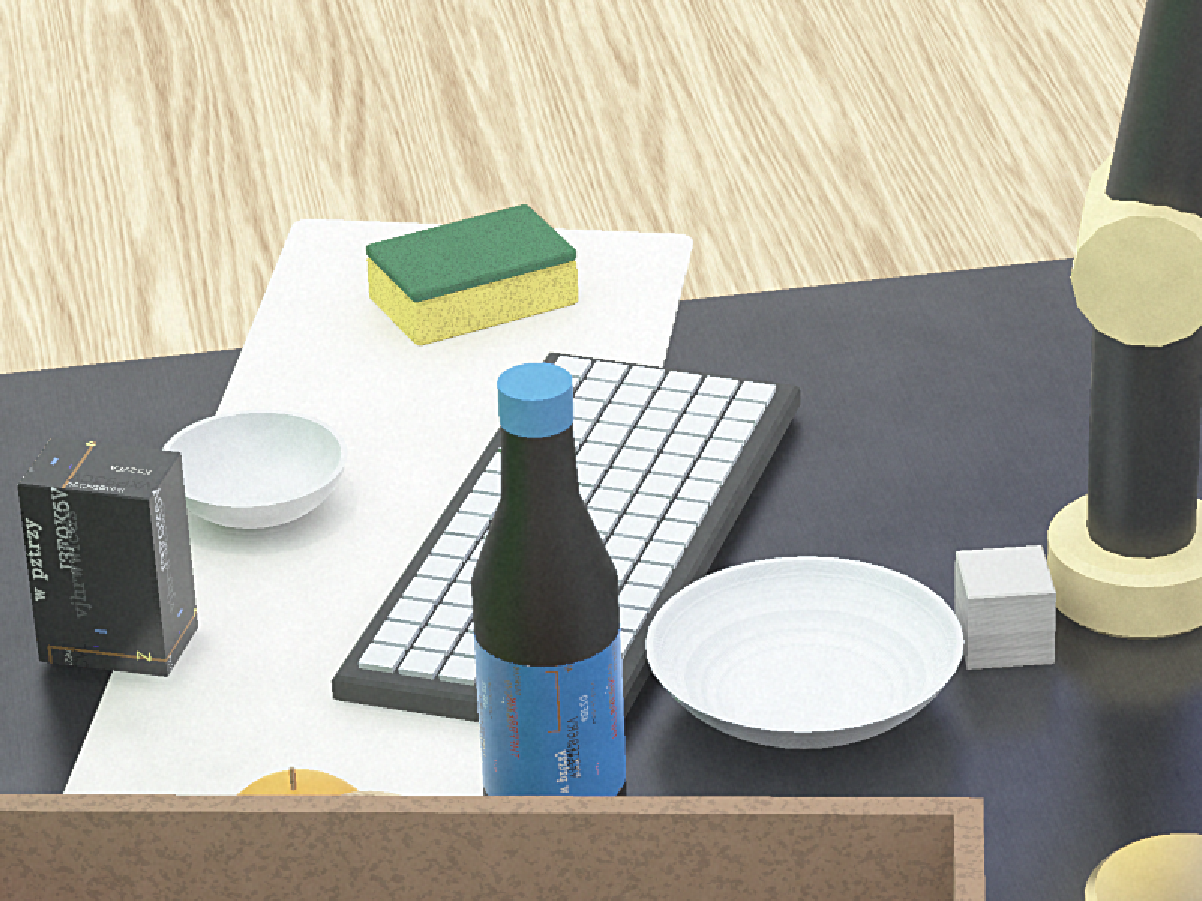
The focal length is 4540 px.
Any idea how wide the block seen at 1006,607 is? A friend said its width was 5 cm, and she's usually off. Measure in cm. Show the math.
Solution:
Depth ≈ 203.2 cm
Edges: (954, 611), (1055, 604)
Size in pixels = √((1055 − 954)² + (611 − 604)²) = 101 px
Physical size = depth × size in pixels ÷ focal length = 203.2 × 101 ÷ 4540 = 4.5 cm
